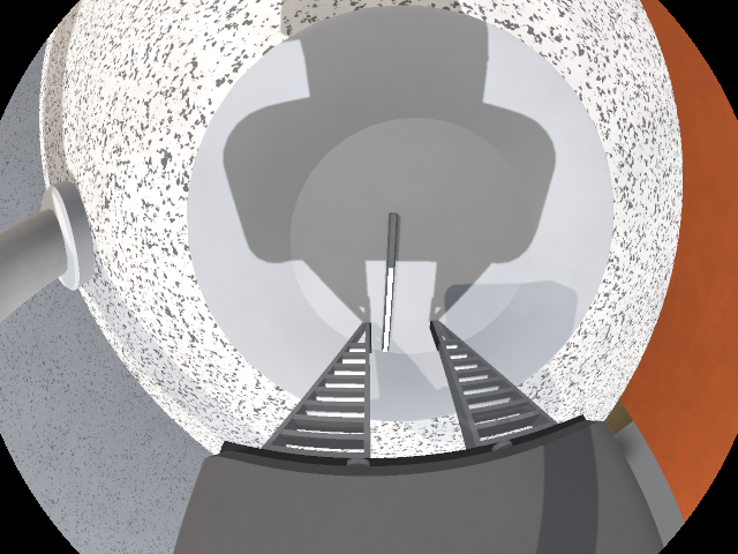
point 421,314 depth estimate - 112 mm
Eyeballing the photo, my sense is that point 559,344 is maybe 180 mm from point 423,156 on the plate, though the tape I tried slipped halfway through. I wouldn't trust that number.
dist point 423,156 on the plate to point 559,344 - 115 mm
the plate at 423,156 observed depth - 83 mm
